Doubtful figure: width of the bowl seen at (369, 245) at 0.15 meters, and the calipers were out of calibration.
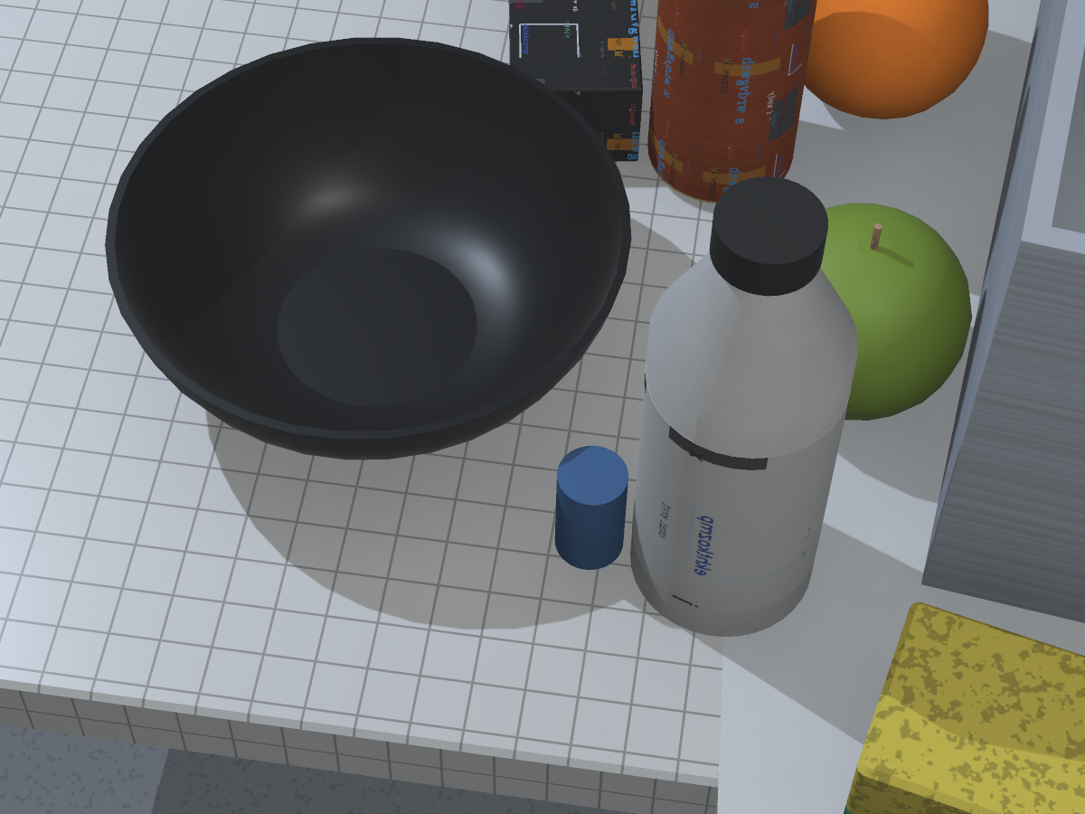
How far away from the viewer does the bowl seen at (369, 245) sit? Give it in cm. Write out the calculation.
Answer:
Actual size ≈ 16.8 cm
Opposite edges: (106, 254), (630, 242)
Size in the image = √((630 - 106)² + (254 - 242)²) = 524 px
Focal length ≈ 2220 px
Depth = focal length · actual size / size in the image = 2220 · 16.8 / 524 = 71.2 cm
